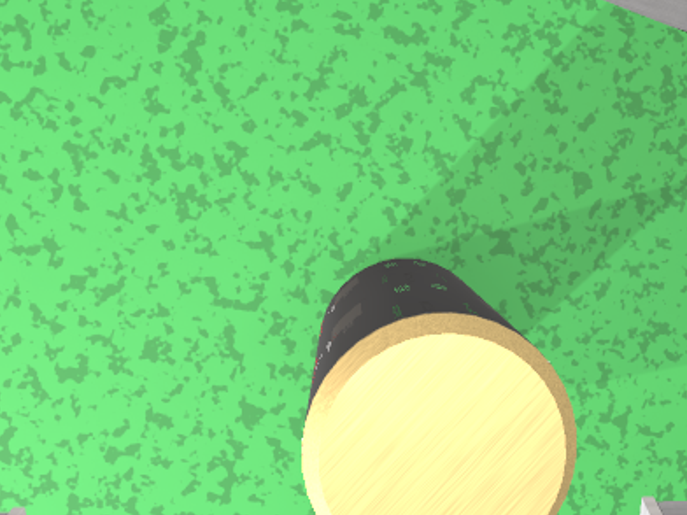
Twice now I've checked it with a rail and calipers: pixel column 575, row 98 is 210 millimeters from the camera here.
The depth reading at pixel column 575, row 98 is 210 millimeters.
